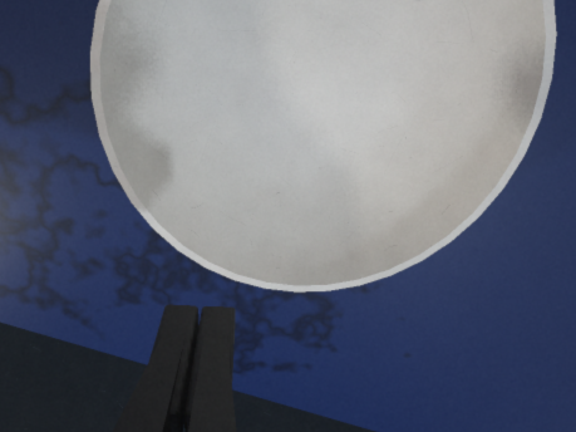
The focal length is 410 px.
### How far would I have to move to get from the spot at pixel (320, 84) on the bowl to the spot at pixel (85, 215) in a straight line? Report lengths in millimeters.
About 125 mm.

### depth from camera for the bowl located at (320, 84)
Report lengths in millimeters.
About 170 mm.

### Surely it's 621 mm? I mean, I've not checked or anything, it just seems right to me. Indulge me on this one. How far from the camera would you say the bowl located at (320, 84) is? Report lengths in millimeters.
About 170 mm.

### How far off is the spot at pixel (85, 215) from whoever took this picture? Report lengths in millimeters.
About 191 mm.

